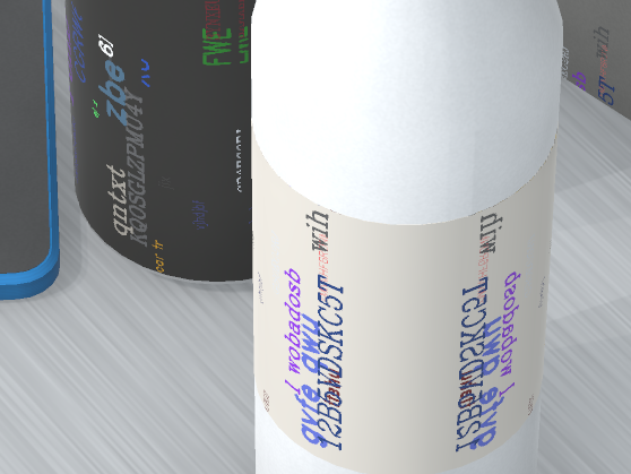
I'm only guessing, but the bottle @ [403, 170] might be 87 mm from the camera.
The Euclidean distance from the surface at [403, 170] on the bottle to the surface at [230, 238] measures 144 mm.
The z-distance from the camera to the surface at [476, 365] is 871 mm.
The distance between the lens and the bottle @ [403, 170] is 824 mm.
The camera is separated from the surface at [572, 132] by 1013 mm.
